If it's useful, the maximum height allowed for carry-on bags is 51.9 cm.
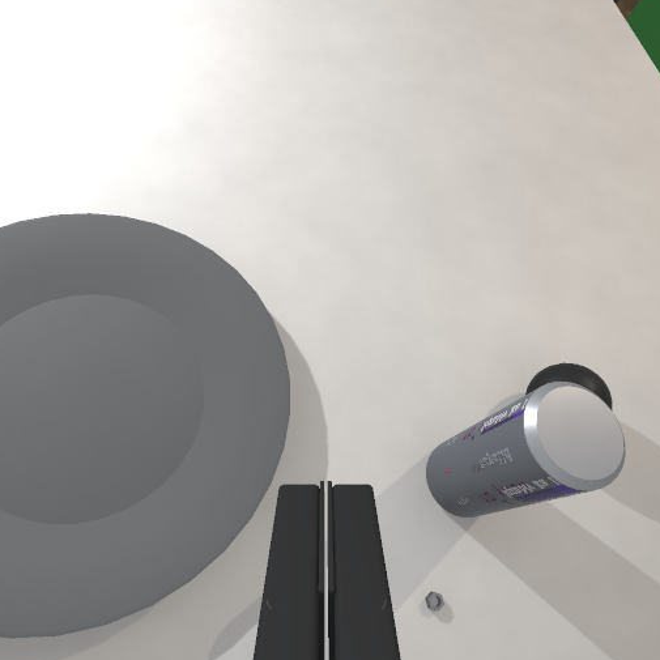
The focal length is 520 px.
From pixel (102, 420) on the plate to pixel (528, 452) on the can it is 25.3 cm.
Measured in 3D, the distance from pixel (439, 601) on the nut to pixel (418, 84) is 47.1 cm.
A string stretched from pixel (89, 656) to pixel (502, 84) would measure 61.2 cm.
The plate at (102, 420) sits 33.1 cm from the camera.
